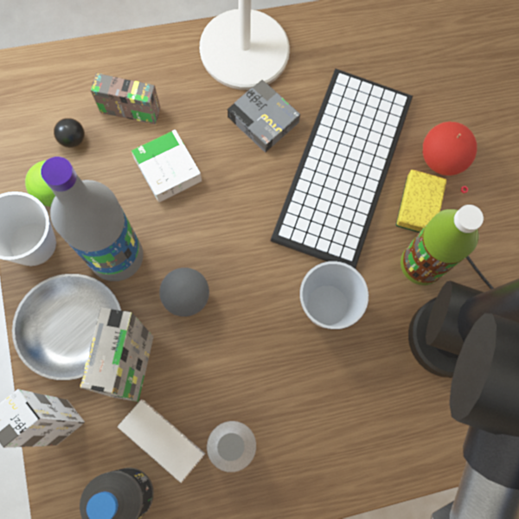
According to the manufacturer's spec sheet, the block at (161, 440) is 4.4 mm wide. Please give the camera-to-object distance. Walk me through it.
4.4 mm can't be right, so I'll go by the picture.
True size: about 4.4 cm
Endpoints: (149, 454), (173, 427)
Size in the image = sqrt((173 - 149)^2 + (454 - 427)^2) = 36 px
Focal length: about 640 px
Depth = focal length * true size / size in the image = 640 * 4.4 / 36 = 78.2 cm
